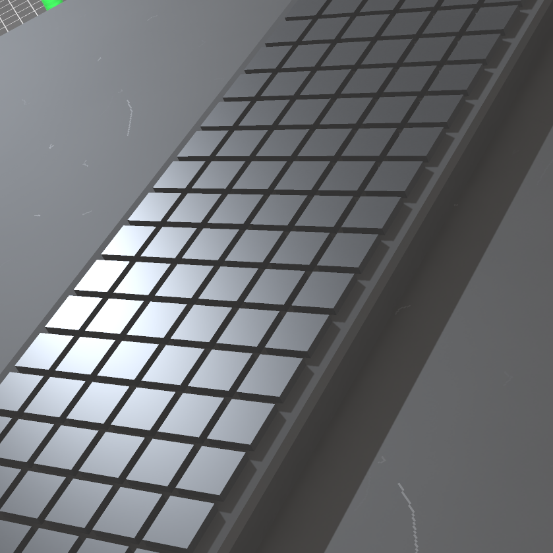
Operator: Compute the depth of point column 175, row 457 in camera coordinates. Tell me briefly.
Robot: Point column 175, row 457 sits 40.9cm from the camera.
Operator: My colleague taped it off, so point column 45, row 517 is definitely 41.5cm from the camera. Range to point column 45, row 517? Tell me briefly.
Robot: Along the camera's viewing axis, point column 45, row 517 is 41.5cm out.
